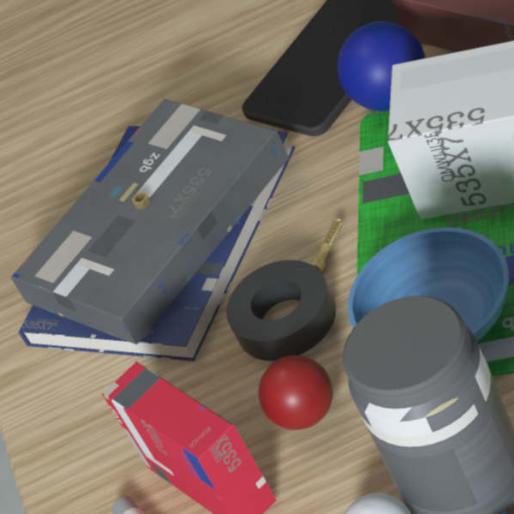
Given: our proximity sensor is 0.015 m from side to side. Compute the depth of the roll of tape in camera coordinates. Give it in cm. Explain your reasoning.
Physical span ≈ 6.2 cm
Edge pixels: (234, 333), (328, 287)
Apparent span = sqrt((328 - 234)^2 + (333 - 287)^2) = 105 px
Focal length ≈ 2200 px
Distance from the camera = focal length * physical span / apparent span = 2200 * 6.2 / 105 = 129.9 cm
